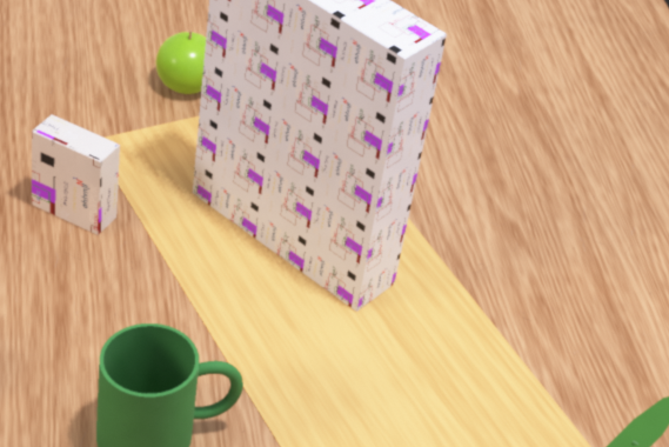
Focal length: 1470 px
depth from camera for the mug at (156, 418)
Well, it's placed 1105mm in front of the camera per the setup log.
1105mm

